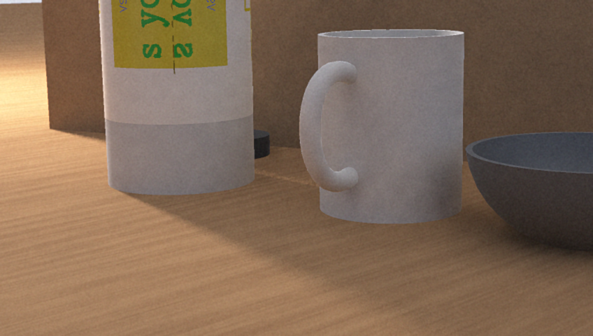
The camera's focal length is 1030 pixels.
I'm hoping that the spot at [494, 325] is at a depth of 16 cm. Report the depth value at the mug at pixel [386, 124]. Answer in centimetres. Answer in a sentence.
The depth of the mug at pixel [386, 124] is 49.4 cm.
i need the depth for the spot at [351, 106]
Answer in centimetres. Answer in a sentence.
Measured from the camera, the spot at [351, 106] is 49.9 cm away.
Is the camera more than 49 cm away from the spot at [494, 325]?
no
